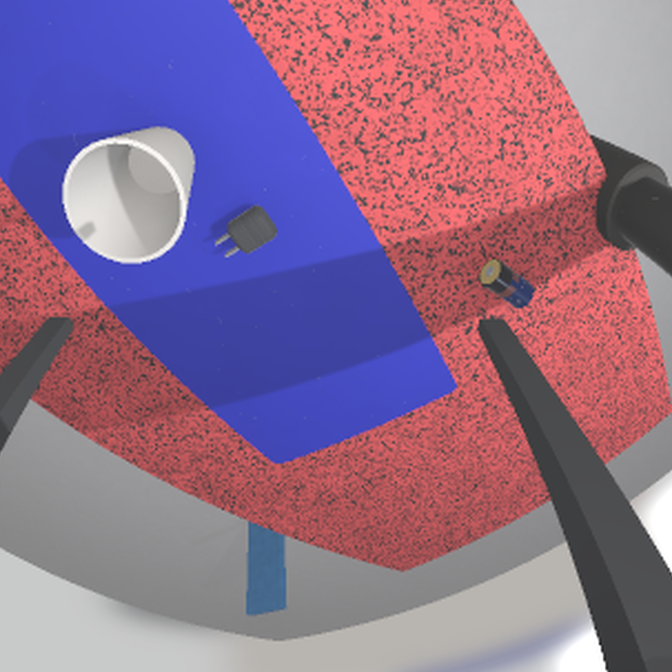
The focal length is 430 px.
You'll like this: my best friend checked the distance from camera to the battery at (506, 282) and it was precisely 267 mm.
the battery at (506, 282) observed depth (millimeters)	267
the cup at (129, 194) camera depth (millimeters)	204
